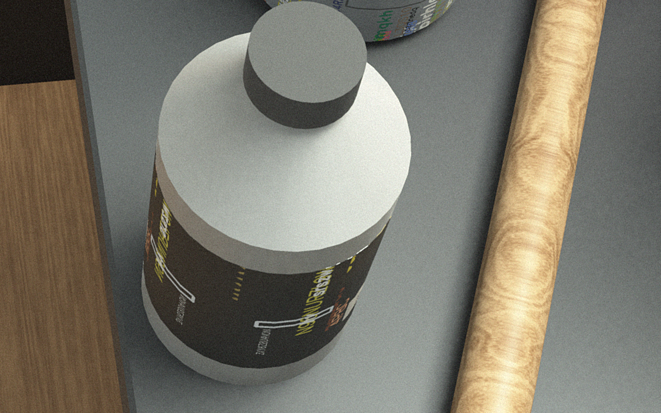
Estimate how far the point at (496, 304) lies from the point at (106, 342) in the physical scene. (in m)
0.838

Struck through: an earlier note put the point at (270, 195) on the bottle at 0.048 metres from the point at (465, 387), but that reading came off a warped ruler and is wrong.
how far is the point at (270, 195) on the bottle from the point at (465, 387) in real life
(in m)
0.117

